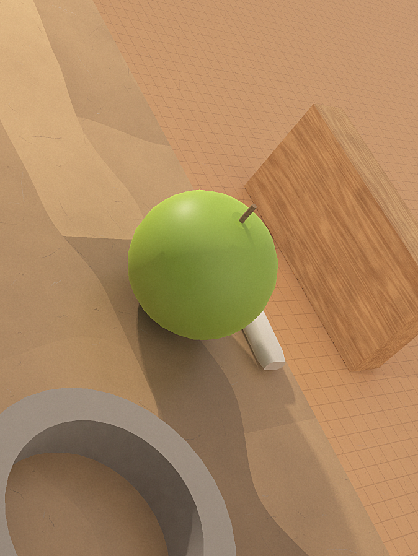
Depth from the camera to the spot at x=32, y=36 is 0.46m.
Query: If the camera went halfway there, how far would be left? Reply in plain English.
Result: That would be 0.23m.
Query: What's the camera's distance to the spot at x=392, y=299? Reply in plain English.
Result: 1.673m from the camera.
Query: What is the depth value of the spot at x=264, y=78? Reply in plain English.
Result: The depth is 2.324m.
